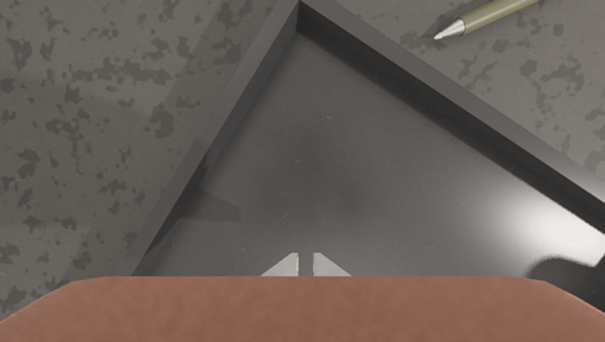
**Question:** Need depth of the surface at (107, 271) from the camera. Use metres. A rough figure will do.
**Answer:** About 0.17 m.

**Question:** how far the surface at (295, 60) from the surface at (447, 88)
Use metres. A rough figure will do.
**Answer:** About 0.08 m.

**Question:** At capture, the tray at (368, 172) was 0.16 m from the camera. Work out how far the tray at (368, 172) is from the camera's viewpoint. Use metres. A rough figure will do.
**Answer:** 0.16 m.

